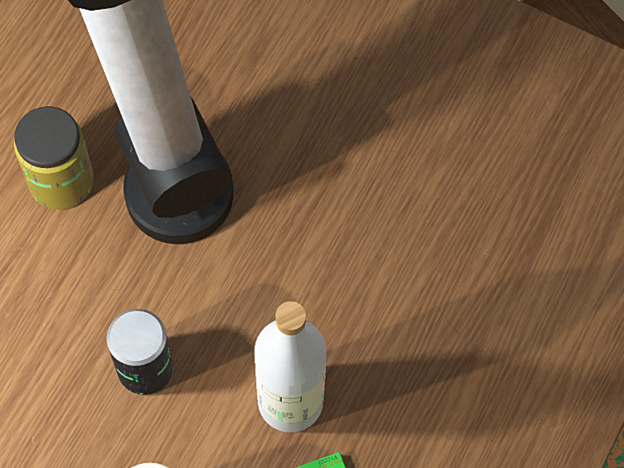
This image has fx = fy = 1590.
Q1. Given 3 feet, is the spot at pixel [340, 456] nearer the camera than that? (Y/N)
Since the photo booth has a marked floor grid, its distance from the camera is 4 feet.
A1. N

